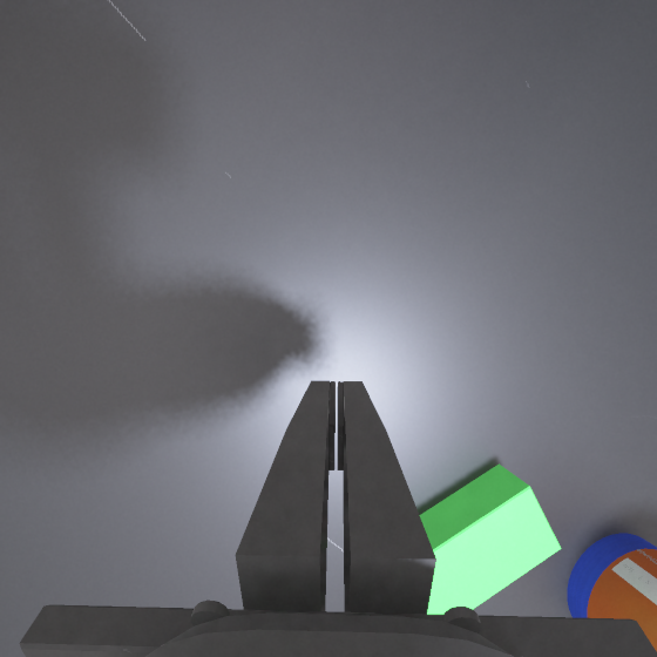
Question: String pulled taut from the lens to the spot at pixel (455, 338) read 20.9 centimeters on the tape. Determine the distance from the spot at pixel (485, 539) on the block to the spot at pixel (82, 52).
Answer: Roughly 30 centimeters.

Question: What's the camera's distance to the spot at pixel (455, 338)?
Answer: 20.9 centimeters.

